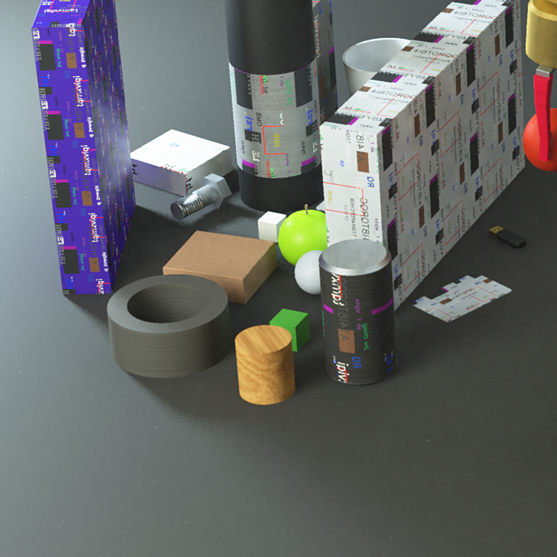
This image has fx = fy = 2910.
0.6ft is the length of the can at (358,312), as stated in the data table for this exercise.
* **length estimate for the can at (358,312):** 0.6ft.
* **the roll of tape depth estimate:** 11.9ft.
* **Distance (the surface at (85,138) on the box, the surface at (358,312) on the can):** 1.5ft.
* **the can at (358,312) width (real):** 0.3ft.
